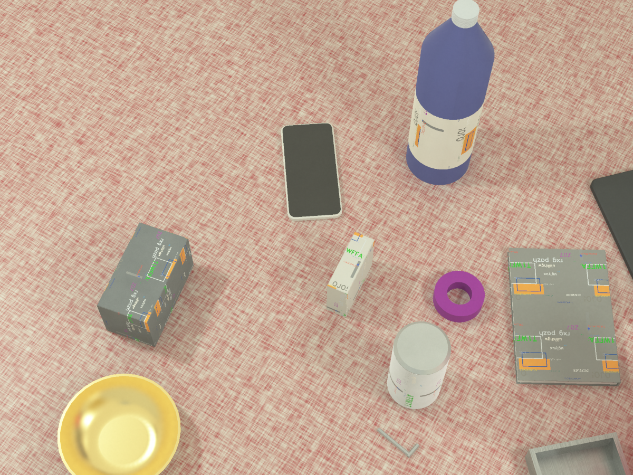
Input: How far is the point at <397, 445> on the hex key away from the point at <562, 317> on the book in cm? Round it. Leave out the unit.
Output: 27
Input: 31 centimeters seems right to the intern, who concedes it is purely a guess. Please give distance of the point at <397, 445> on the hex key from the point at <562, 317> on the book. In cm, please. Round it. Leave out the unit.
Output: 27
